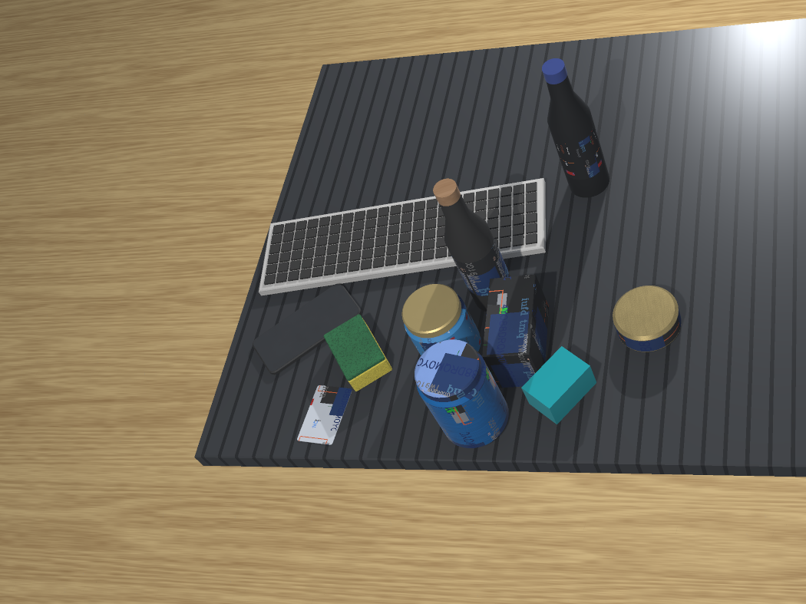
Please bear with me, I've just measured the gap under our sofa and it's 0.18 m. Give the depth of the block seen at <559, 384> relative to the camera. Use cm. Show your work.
Real span ≈ 8.2 cm
Opposite edges: (536, 408), (581, 361)
Span in pixels = sqrt((581 - 536)^2 + (408 - 361)^2) = 65 px
Focal length ≈ 1140 px
Distance = focal length * real span / span in pixels = 1140 * 8.2 / 65 = 143.8 cm
